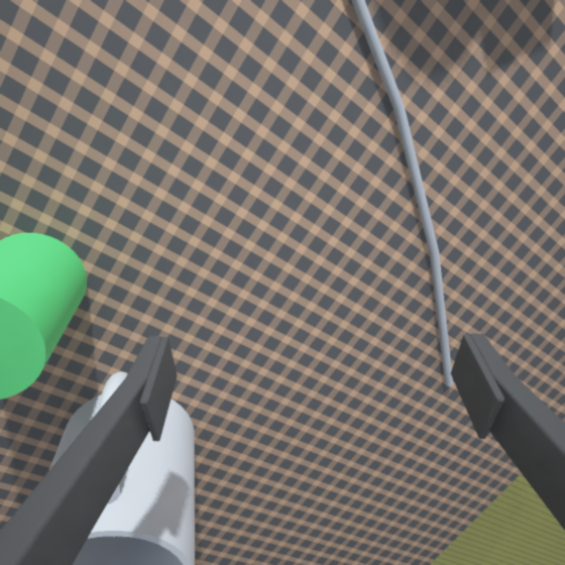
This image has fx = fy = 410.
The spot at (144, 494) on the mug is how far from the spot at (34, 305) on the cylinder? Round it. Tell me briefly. I'd say 9 centimeters.
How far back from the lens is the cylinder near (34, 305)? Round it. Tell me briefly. Somewhere near 15 centimeters.
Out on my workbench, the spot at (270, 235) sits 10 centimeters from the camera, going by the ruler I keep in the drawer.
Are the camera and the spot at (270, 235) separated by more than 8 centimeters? yes
